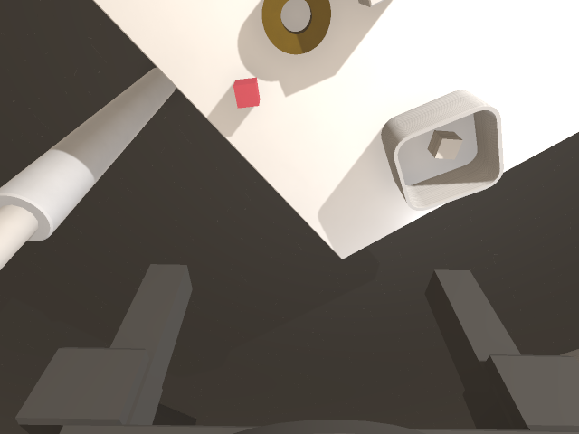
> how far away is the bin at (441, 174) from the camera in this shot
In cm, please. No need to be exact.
47cm
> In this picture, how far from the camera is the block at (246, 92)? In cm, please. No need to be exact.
37cm
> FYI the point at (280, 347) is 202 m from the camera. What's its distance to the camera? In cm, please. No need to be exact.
It looks closer to 202cm, so I'd double-check that 202 m.
